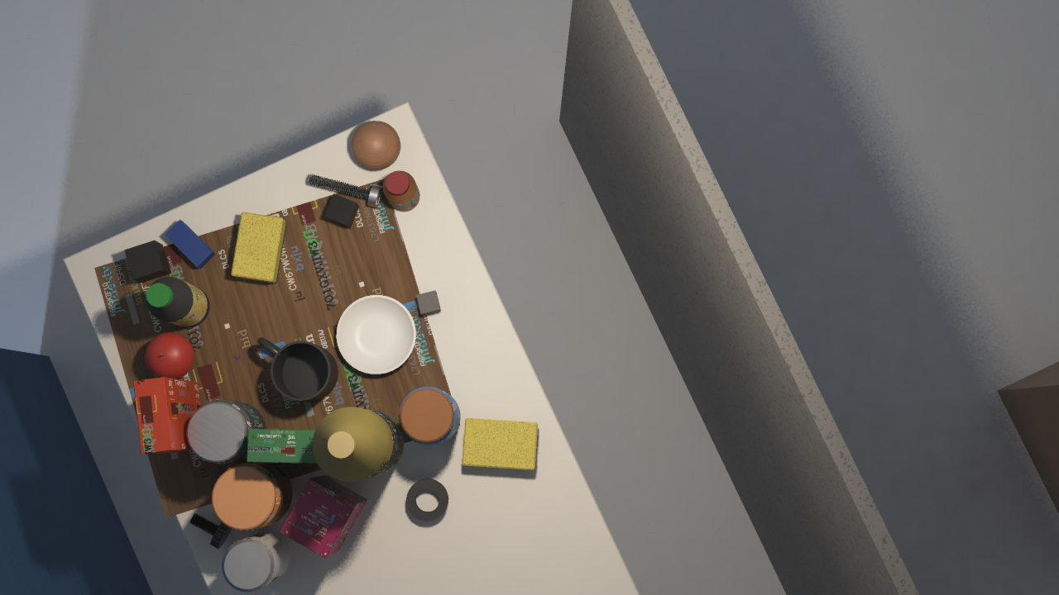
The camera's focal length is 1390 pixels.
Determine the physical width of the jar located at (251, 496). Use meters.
0.11 meters
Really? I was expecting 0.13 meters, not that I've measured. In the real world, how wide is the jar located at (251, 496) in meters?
0.11 meters
